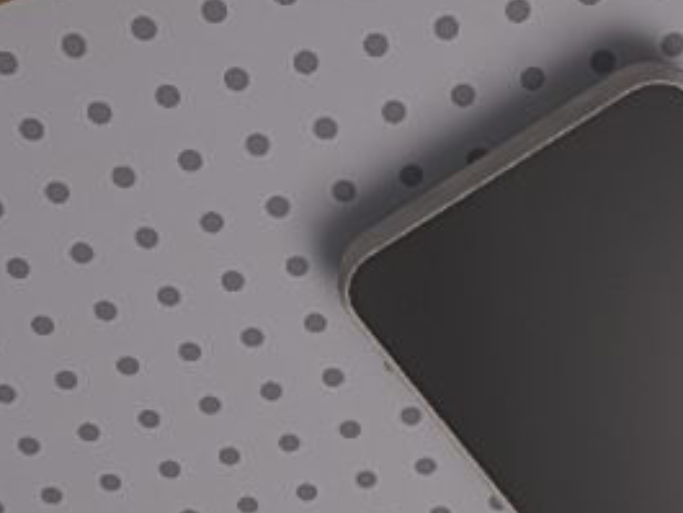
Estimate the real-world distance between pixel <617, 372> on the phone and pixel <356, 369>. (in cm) 5 centimeters.
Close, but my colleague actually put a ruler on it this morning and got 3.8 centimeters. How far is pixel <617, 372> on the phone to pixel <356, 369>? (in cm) 3.8 centimeters.
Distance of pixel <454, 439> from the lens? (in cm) 15.6 centimeters.
